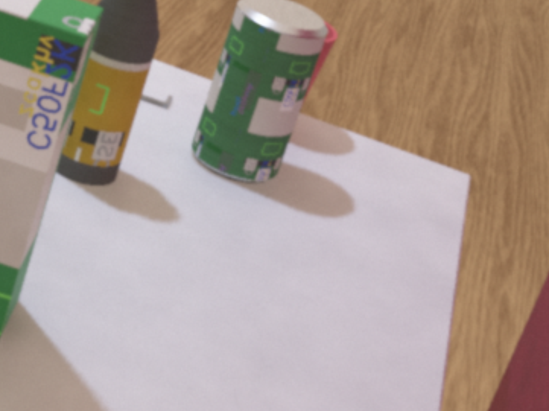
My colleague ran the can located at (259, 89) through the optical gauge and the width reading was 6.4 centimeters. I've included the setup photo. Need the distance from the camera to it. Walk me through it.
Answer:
True span = 6.4 cm (your figure)
Endpoints: (215, 75), (302, 104)
Span in pixels = sqrt((302 - 215)^2 + (104 - 75)^2) = 92 px
Focal length ≈ 1530 px
Distance = focal length * true span / span in pixels = 1530 * 6.4 / 92 = 106.4 cm
